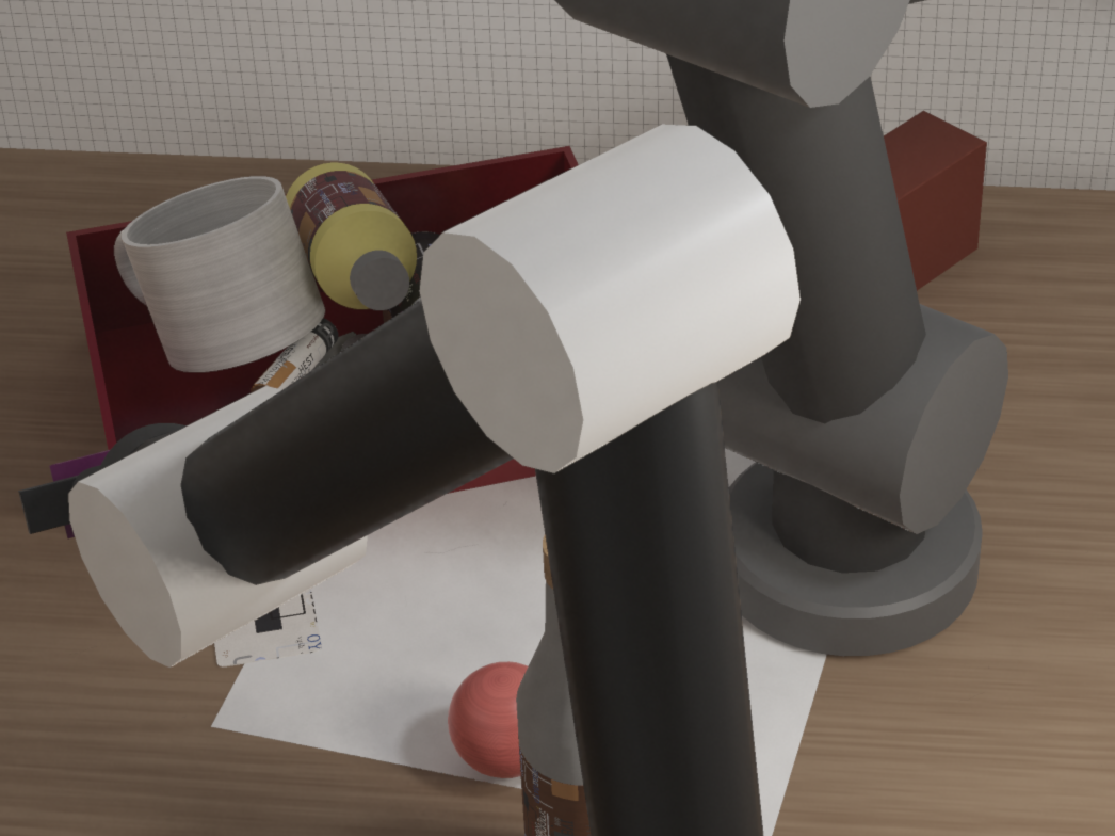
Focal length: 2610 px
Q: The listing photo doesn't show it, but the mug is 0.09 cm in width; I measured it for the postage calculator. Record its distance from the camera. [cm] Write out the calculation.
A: 0.09 cm can't be right, so I'll go by the picture.
True span: about 9.1 cm
Edges: (144, 303), (301, 247)
Apparent span = sqrt((301 - 144)^2 + (303 - 247)^2) = 167 px
Depth = focal length * true span / apparent span = 2610 * 9.1 / 167 = 142.2 cm
